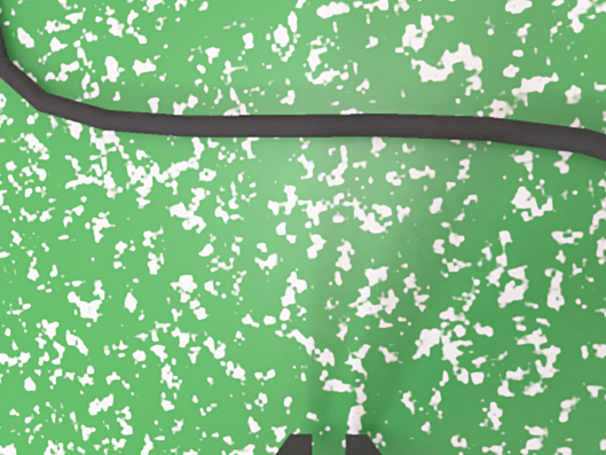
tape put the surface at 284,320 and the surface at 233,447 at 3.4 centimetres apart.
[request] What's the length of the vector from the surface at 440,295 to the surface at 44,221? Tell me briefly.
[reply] Straight line: 9.9 centimetres.
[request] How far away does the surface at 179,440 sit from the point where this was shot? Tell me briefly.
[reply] The camera is 14.2 centimetres from the surface at 179,440.
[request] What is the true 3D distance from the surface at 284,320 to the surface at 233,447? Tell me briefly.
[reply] It comes to 3.4 centimetres.
